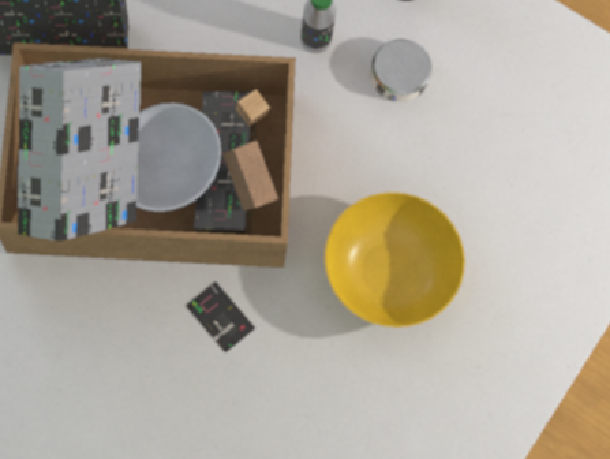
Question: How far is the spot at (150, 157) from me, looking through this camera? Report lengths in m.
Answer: Close to 2.02 m.

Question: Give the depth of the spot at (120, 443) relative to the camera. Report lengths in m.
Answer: I'd say 1.97 m.

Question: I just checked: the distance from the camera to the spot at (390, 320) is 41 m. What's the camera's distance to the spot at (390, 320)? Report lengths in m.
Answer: 41 m can't be right. It looks like about 2.01 m.

